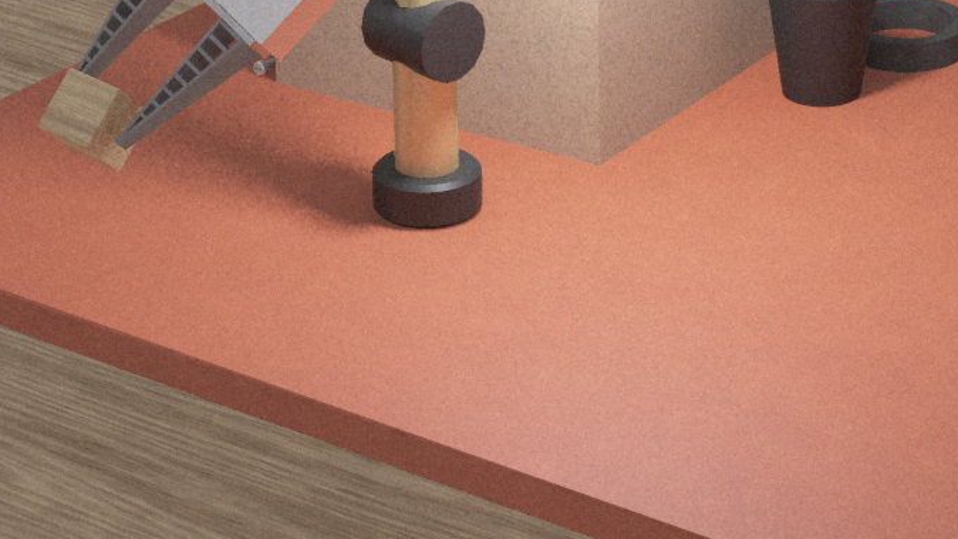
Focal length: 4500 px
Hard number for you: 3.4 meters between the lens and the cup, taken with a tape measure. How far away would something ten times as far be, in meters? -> 34 meters
